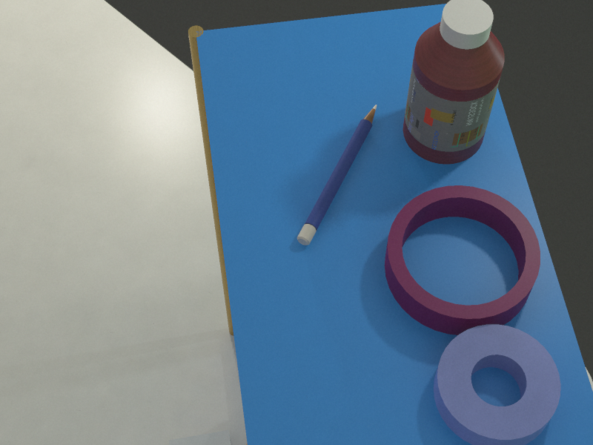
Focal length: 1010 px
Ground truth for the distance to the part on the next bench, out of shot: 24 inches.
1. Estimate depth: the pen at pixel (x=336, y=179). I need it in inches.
Around 26.2 inches
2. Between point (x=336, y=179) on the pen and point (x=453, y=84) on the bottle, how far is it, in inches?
Around 4.1 inches
